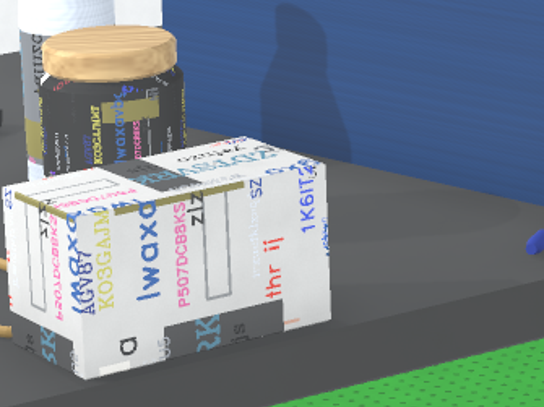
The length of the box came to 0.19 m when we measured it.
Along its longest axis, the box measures 0.19 m.
